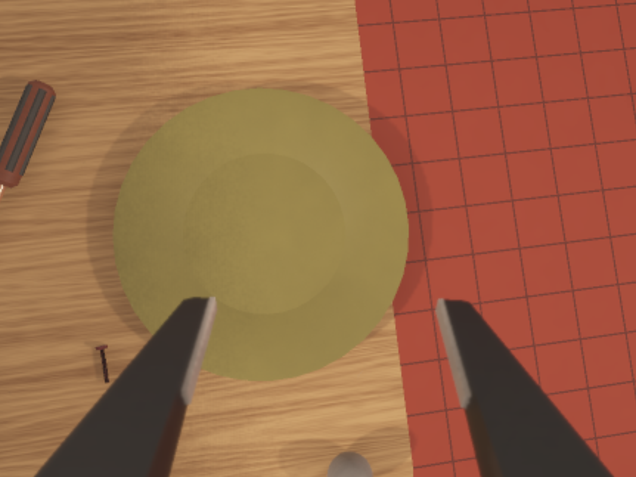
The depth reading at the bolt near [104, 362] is 29cm.
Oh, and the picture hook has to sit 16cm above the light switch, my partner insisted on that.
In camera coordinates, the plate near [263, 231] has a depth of 30cm.
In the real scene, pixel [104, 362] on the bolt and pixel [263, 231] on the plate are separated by 13cm, point to point.
